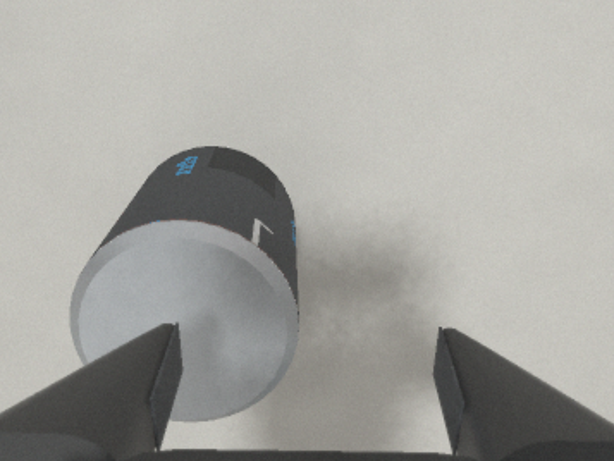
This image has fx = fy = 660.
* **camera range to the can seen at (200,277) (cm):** 20.4
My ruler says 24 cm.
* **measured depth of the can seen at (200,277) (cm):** 24
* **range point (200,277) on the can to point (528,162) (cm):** 20.9
